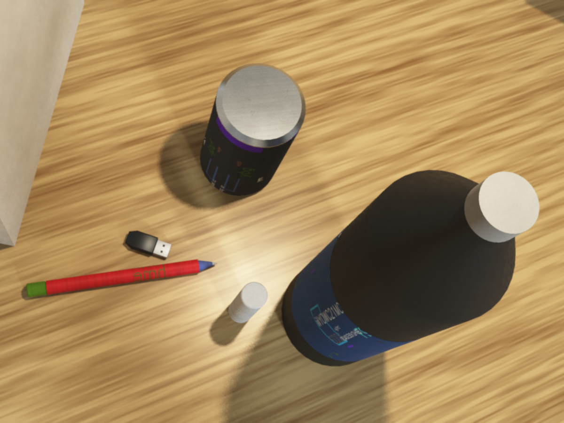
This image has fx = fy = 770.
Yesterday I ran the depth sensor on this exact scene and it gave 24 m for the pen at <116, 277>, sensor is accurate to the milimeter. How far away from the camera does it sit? 24 m can't be right. It looks like about 24 inches.
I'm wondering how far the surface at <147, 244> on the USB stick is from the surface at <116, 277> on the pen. 1.5 inches
